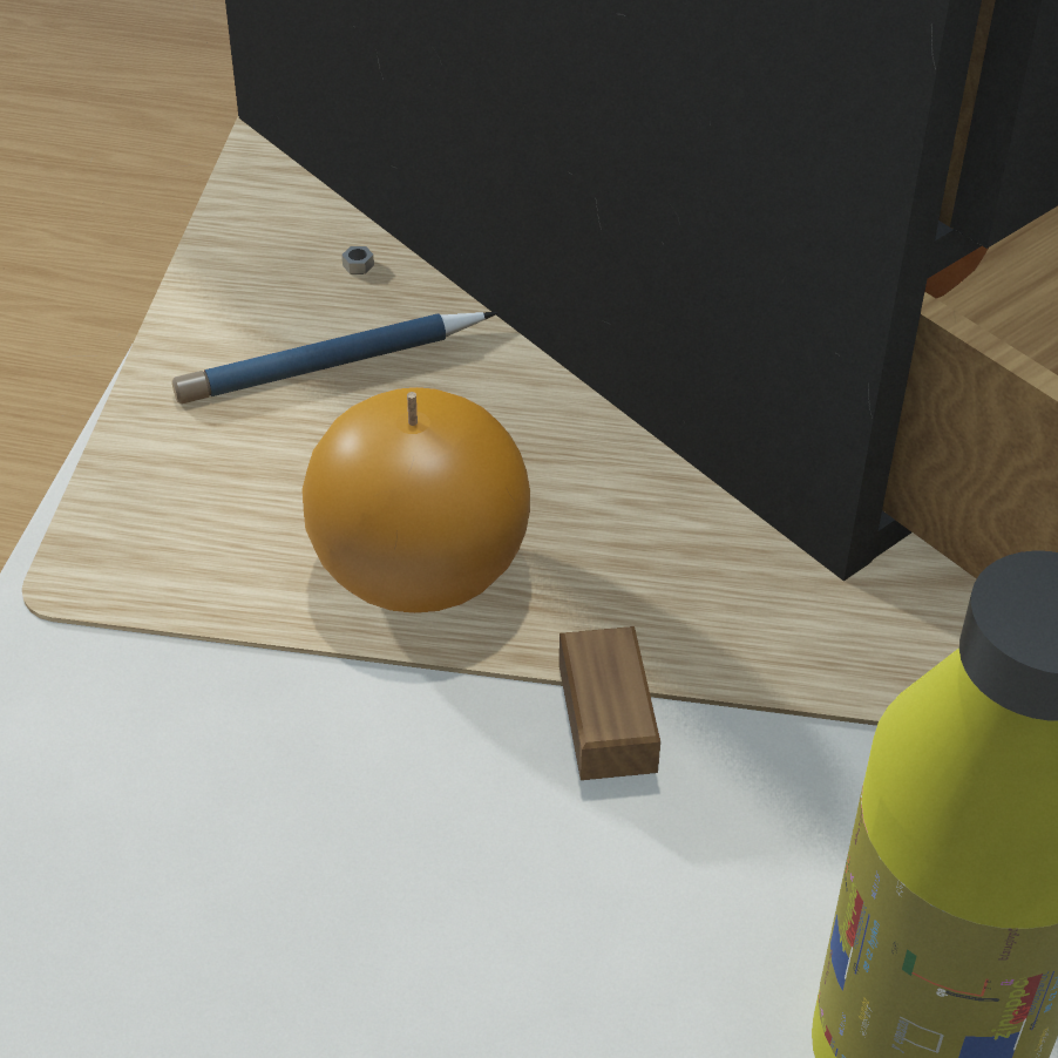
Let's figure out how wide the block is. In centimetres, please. 2.2 centimeters
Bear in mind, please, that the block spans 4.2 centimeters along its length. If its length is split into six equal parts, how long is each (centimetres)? 0.7 centimeters
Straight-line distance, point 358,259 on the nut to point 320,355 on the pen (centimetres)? 6.2 centimeters
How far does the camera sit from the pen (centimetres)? 62.9 centimeters
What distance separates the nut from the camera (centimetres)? 67.8 centimeters
